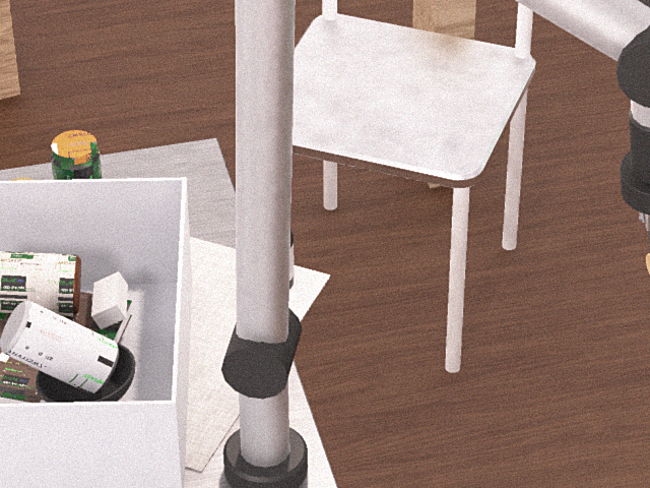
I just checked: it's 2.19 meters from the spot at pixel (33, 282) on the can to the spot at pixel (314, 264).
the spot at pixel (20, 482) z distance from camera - 3.02 meters
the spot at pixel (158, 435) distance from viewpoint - 2.96 meters
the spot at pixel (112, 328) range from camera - 3.27 meters
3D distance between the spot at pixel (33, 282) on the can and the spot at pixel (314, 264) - 2.19 meters
